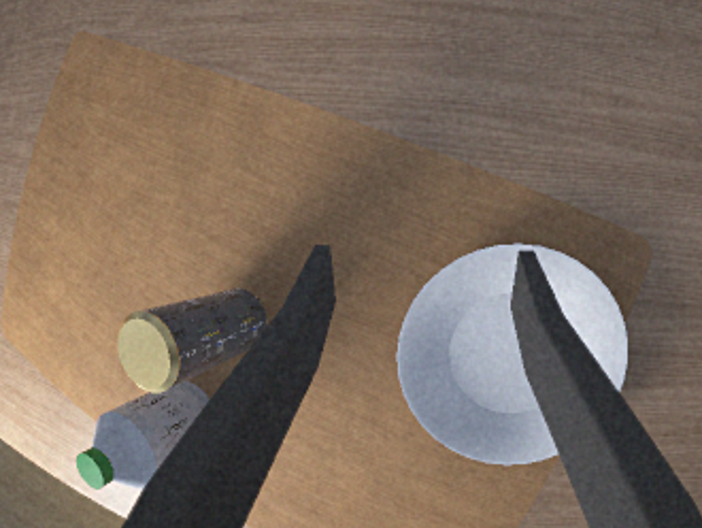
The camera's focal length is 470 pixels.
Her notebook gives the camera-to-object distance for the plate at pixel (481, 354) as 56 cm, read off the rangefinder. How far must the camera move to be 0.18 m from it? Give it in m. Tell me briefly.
Going by the figure you gave, it's 0.38 m.
